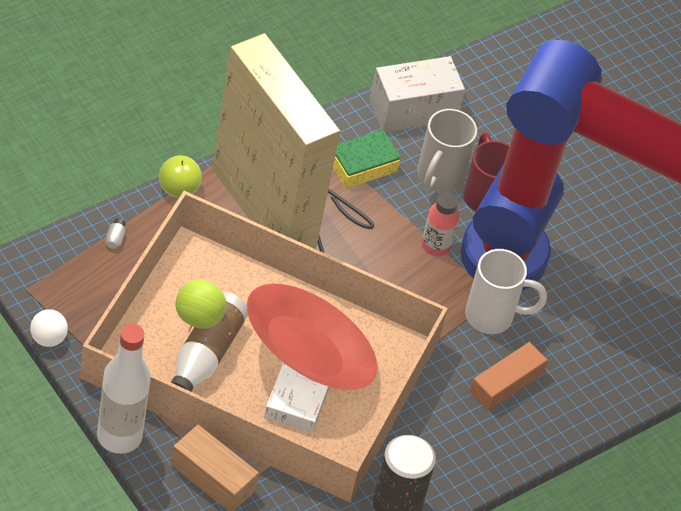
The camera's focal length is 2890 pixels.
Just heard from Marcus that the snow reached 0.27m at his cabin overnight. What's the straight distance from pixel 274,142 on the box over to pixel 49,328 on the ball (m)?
0.39 m or so.
